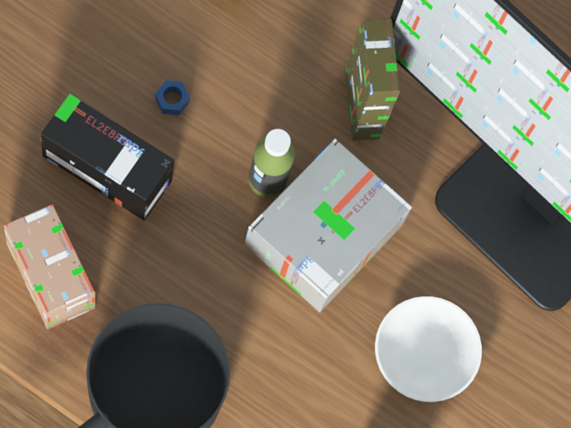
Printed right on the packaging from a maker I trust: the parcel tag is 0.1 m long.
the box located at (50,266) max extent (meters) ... 0.14
